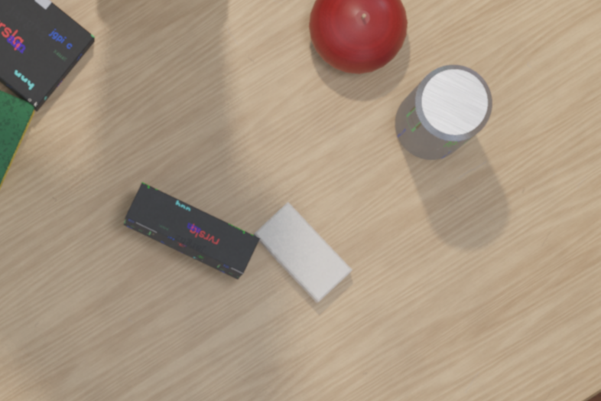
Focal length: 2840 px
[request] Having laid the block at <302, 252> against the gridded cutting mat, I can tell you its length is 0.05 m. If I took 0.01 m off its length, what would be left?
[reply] 0.04 m
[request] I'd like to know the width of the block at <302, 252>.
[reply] 0.03 m
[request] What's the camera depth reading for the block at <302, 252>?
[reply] 1.54 m
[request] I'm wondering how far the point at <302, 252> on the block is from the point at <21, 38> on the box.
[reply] 0.19 m
